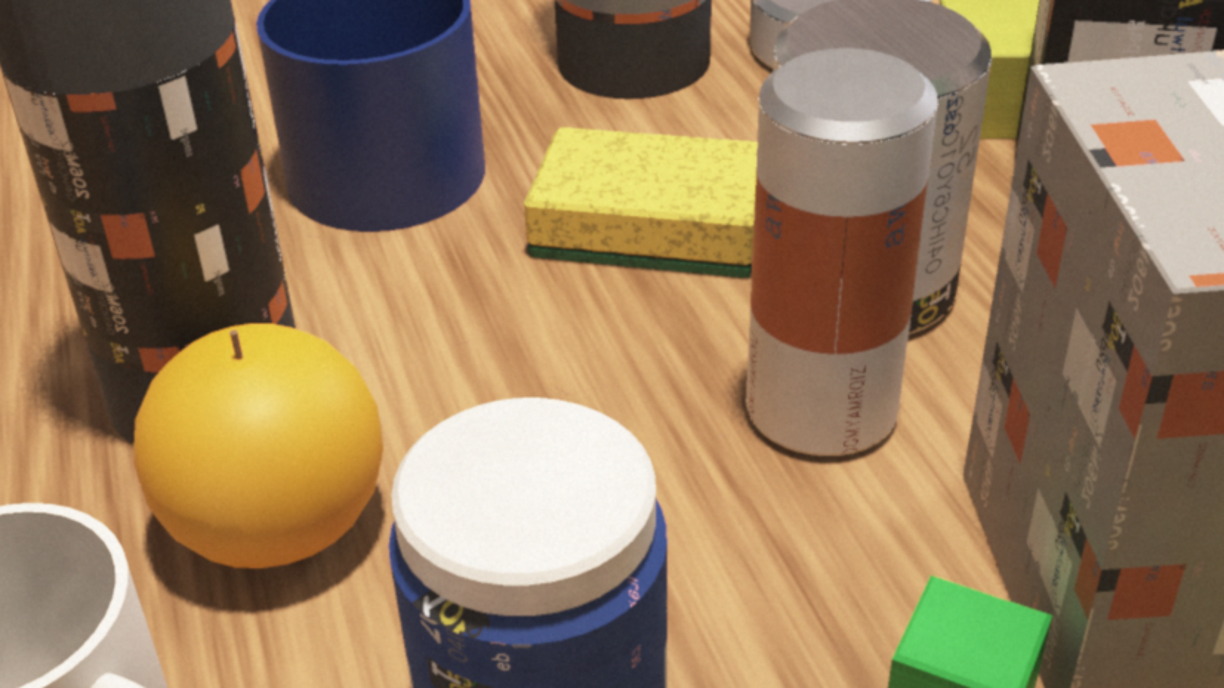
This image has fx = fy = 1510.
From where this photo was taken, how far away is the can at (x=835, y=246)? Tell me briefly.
The camera is separated from the can at (x=835, y=246) by 466 millimeters.
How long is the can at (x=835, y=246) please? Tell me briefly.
The true length of the can at (x=835, y=246), not its pixel size, is 137 millimeters.
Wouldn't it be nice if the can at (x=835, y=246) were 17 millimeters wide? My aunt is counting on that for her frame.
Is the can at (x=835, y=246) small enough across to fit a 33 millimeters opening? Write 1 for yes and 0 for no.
0
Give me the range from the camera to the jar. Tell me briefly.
The z-distance from the camera to the jar is 363 millimeters.
